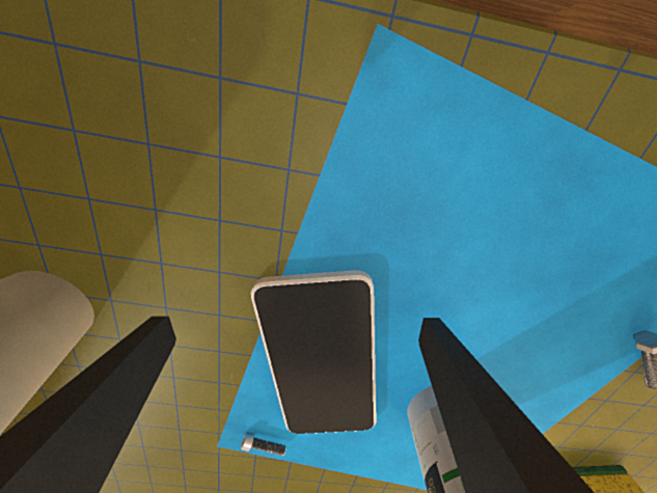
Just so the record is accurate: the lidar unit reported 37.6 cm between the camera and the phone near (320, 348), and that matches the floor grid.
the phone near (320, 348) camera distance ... 37.6 cm
